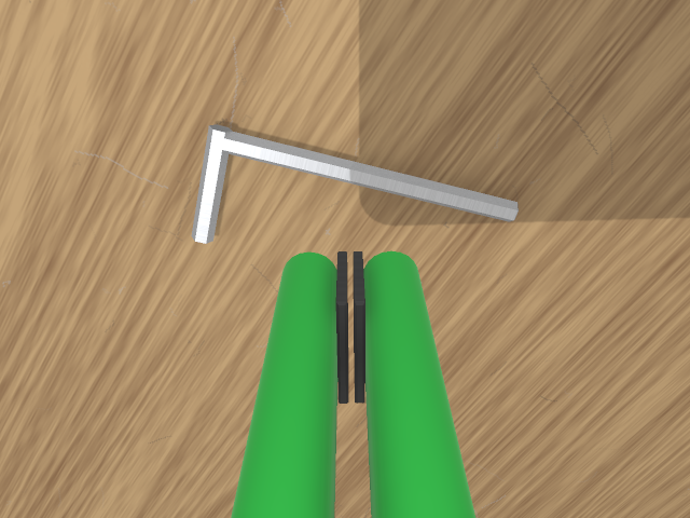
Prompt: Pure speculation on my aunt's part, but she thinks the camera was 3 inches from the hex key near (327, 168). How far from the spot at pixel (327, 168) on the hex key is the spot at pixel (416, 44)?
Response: 1.4 inches

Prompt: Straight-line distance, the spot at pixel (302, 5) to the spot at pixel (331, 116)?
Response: 1 inch

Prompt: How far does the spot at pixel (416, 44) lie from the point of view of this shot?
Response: 5.2 inches

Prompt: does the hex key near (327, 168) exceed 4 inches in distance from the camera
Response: yes

